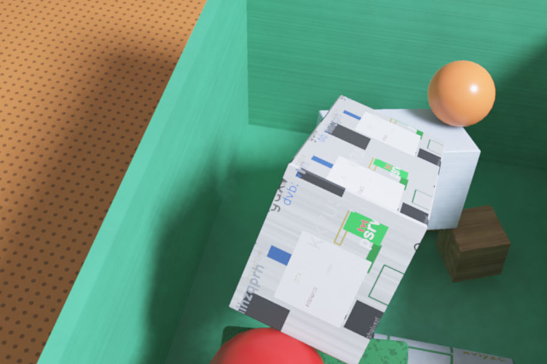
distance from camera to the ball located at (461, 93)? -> approx. 53.3 cm
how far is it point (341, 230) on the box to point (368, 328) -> approx. 5 cm
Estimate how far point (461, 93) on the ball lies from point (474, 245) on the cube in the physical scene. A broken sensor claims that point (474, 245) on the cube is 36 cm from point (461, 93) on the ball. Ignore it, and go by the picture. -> approx. 10.6 cm
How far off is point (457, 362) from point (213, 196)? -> approx. 21.4 cm
